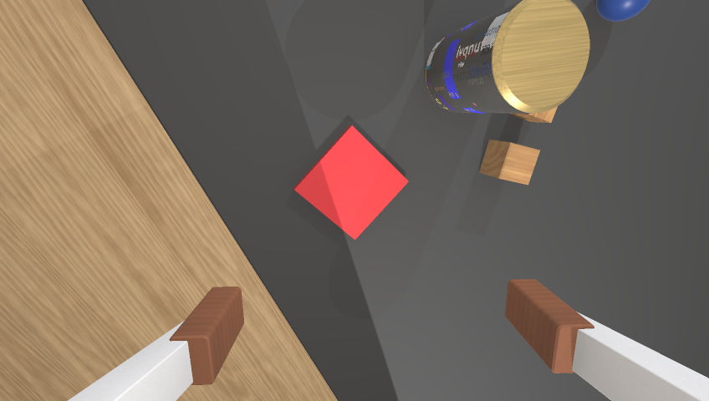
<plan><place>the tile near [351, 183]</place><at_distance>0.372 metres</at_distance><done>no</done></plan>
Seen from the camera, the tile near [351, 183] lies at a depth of 0.313 metres.
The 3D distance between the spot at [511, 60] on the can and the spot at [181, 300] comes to 1.302 metres.
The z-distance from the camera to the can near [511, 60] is 0.21 metres.
